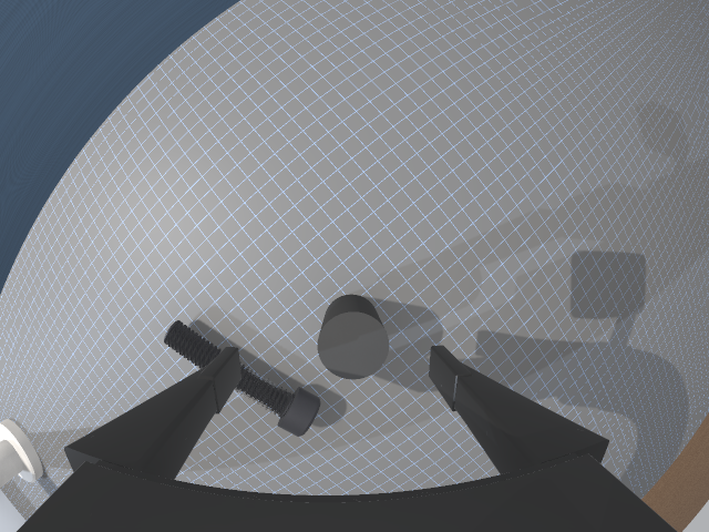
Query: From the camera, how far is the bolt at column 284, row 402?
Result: Approximately 18.9 cm.
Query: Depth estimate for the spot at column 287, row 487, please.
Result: Approximately 21.7 cm.
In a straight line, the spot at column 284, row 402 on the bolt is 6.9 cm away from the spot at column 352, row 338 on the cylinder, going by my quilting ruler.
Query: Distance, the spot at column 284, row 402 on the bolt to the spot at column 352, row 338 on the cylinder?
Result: 6.9 cm.
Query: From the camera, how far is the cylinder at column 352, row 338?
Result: Approximately 14.1 cm.
